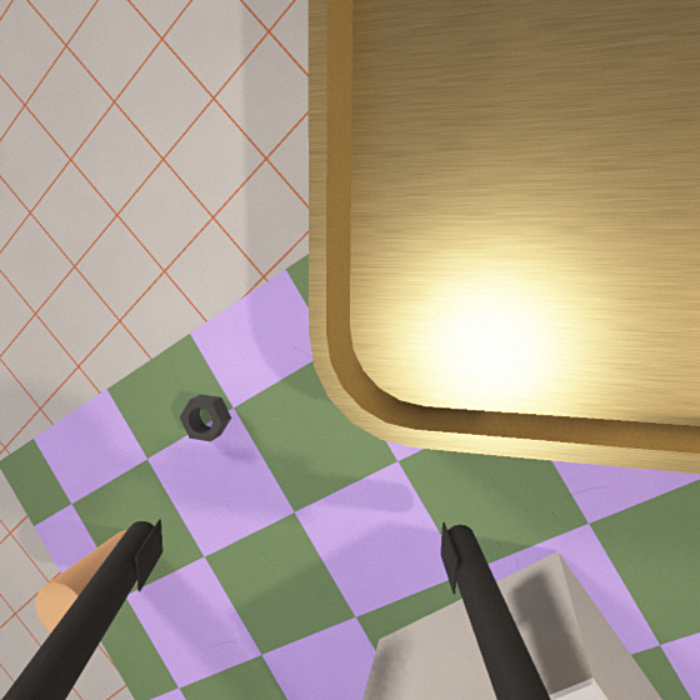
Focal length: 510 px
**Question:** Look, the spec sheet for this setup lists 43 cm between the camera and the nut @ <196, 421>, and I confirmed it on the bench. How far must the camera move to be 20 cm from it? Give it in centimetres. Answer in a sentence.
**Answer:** That would be 23 cm.

